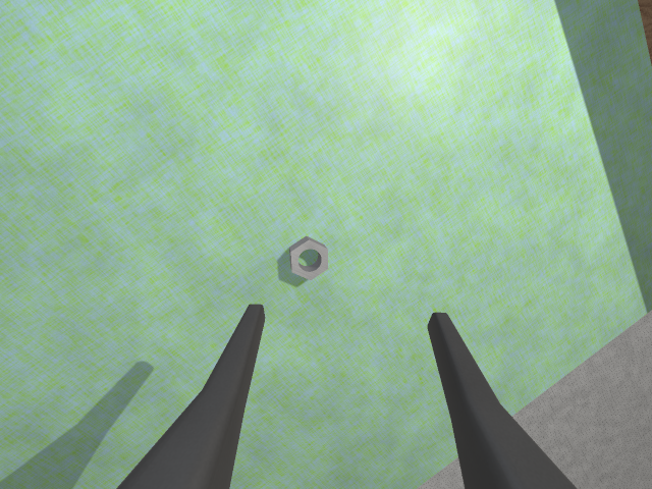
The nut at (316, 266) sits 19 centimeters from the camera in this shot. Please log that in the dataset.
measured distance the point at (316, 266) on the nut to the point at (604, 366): 150 centimeters.
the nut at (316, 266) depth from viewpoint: 19 centimeters.
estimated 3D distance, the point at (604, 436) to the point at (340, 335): 171 centimeters.
